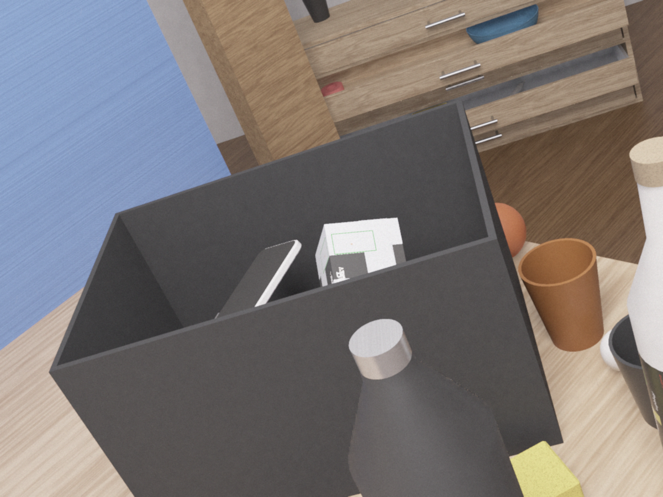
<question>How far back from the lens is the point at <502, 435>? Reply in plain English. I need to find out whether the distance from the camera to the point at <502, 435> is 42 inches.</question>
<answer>The camera sees the point at <502, 435> at a depth of 31 inches.</answer>
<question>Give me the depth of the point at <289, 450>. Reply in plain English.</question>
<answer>The range from the camera to the point at <289, 450> is 32 inches.</answer>
